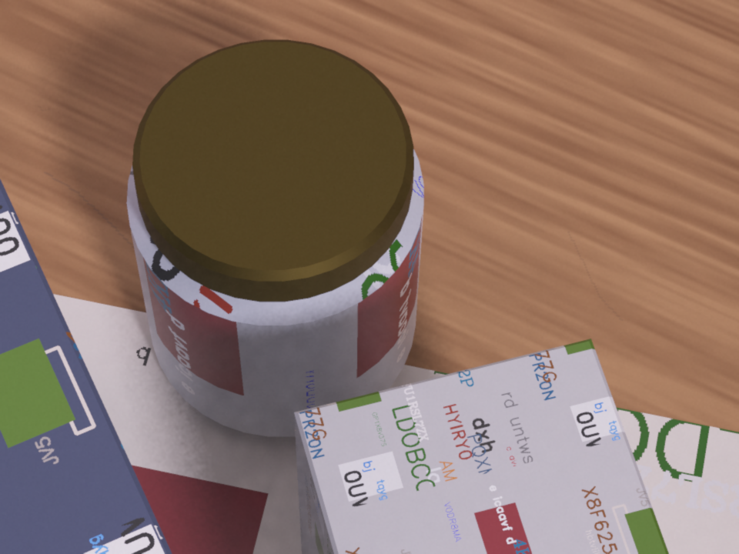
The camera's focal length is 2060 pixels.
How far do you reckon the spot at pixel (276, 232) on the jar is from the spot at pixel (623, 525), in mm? 125 mm
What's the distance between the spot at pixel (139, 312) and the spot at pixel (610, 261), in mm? 139 mm
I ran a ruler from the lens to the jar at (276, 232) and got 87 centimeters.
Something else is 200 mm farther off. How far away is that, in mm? 1070 mm
